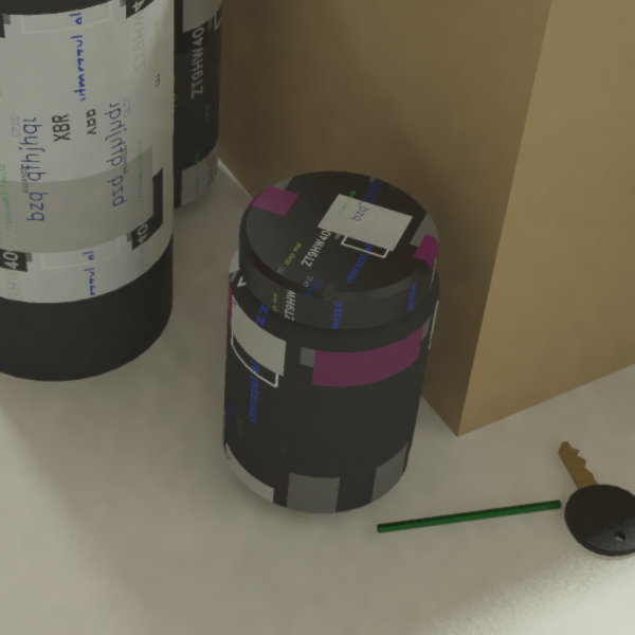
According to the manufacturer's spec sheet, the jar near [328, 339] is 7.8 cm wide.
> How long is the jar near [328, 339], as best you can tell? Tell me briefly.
13.9 cm end to end.
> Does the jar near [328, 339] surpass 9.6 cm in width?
No.
